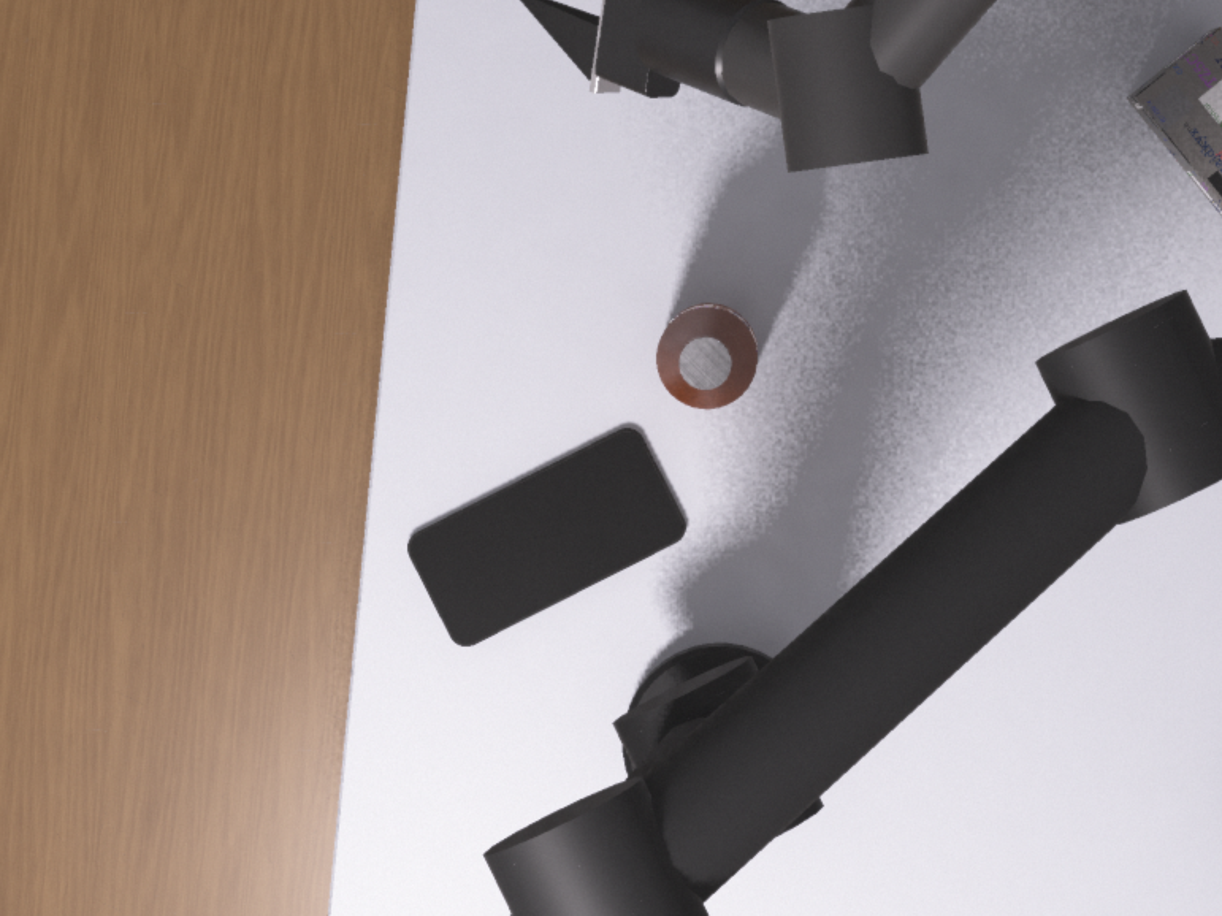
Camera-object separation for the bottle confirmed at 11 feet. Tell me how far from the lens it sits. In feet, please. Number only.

11

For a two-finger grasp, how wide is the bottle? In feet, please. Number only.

0.2

